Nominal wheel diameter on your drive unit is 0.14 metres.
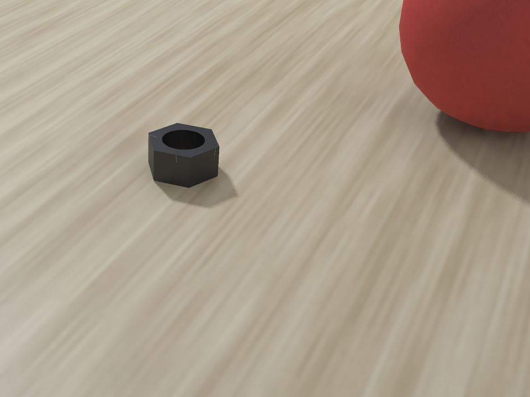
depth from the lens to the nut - 0.24 metres.
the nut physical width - 0.02 metres.
